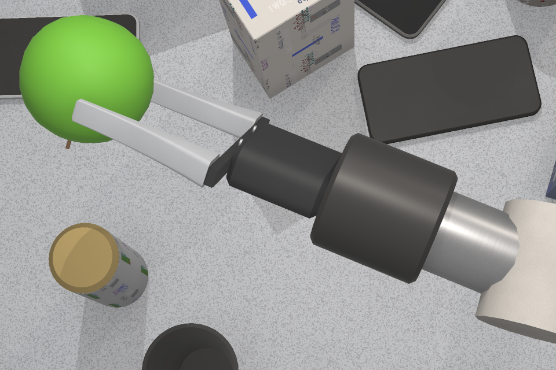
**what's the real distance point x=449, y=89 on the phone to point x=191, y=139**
about 22.7 centimeters

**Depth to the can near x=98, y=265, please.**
about 85.3 centimeters

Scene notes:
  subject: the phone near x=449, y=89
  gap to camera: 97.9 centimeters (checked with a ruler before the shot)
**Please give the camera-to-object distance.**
97.9 centimeters

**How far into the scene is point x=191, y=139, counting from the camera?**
about 99.4 centimeters

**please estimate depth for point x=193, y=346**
about 93.6 centimeters

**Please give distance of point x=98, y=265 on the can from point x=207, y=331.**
about 9.7 centimeters

